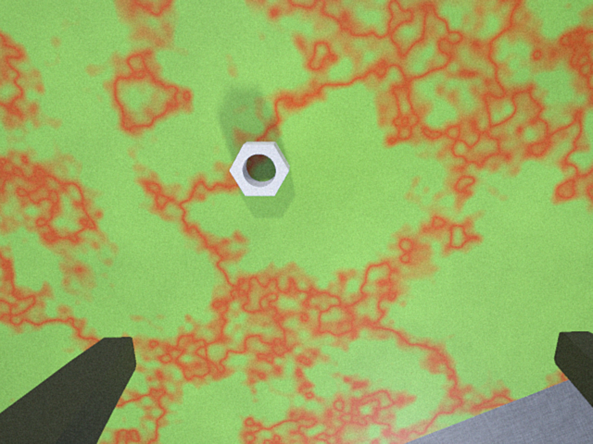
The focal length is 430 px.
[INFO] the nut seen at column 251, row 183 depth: 17 cm
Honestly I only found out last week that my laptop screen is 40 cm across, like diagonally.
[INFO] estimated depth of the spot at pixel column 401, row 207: 18 cm
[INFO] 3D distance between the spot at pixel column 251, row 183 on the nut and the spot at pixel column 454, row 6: 10 cm
